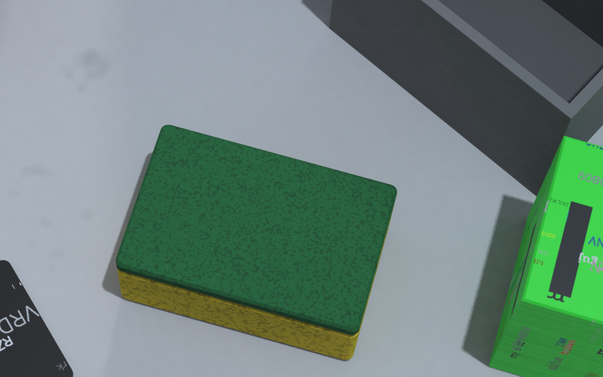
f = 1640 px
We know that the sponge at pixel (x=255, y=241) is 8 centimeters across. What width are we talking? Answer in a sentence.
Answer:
I'll go with the given 8 centimeters.
